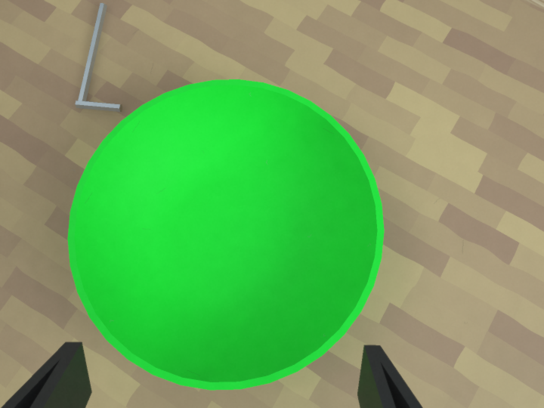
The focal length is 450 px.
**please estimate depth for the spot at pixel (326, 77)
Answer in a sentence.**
The camera is 25.4cm from the spot at pixel (326, 77).

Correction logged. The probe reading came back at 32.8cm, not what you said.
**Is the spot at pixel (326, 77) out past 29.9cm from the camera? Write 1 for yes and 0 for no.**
1

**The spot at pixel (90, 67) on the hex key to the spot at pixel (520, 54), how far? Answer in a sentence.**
It comes to 31.7cm.

